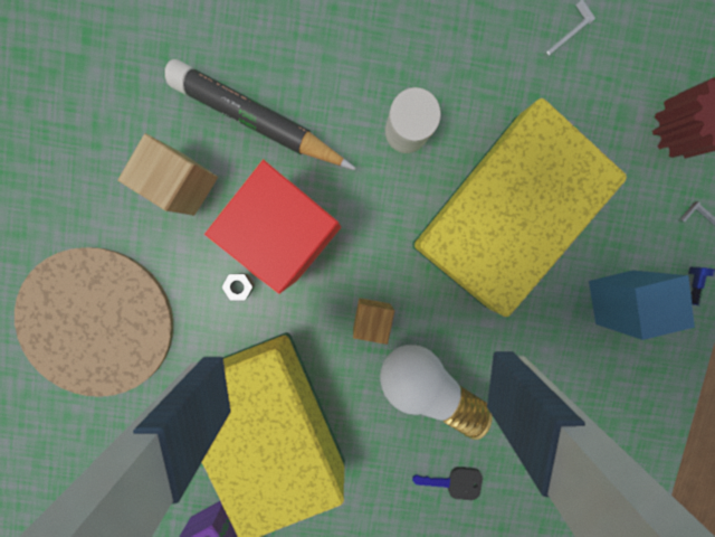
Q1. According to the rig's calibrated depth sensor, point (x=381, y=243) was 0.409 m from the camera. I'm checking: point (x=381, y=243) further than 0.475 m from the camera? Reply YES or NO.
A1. NO

